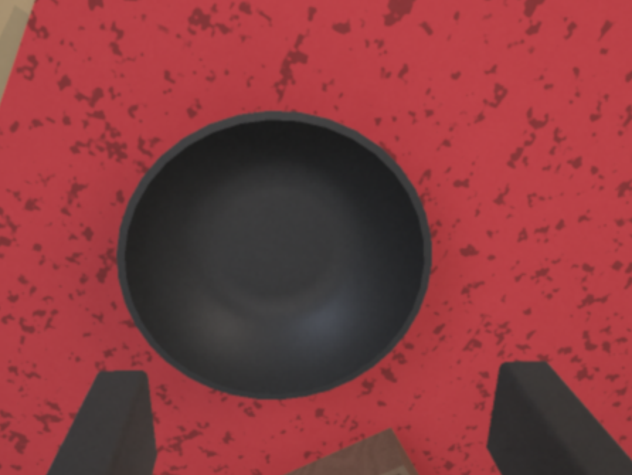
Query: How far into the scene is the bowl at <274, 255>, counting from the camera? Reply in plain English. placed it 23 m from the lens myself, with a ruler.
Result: Roughly 22.7 cm. The 23 m figure must have the wrong number or unit.
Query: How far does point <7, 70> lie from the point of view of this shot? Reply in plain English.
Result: Approximately 19.6 cm.
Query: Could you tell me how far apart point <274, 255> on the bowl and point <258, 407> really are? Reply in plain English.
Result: roughly 8.2 cm
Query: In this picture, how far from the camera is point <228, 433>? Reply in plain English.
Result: 26.3 cm, roughly.
